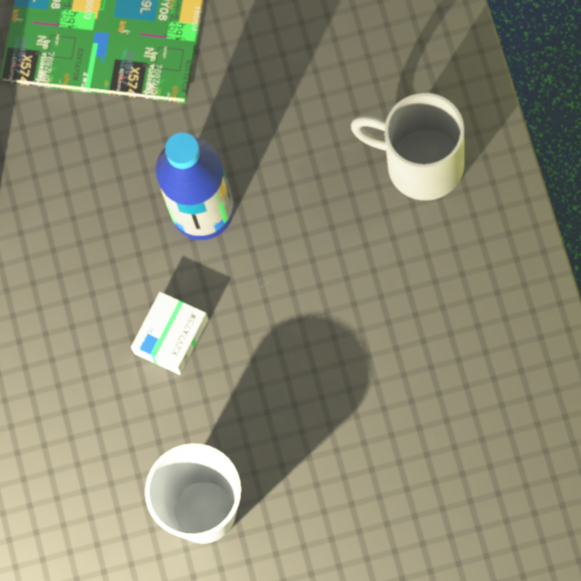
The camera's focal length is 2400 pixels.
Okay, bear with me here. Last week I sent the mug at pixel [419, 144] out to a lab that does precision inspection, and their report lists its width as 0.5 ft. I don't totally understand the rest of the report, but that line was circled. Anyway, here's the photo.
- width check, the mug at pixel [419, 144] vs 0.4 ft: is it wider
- Yes
